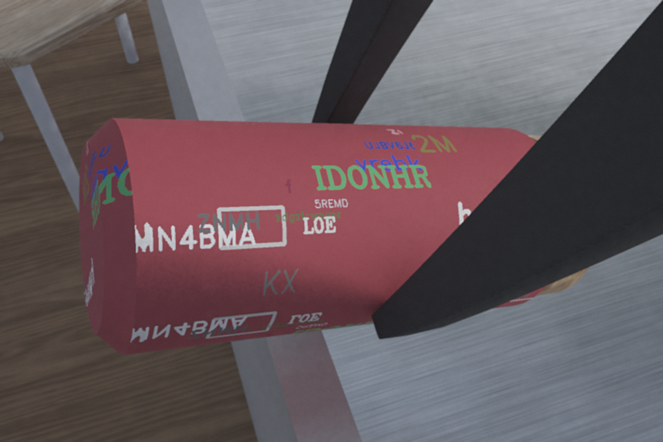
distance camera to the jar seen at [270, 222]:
161 millimeters
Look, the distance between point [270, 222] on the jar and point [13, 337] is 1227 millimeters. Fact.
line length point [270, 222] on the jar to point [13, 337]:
1227 millimeters
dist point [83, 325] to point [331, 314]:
1171 millimeters
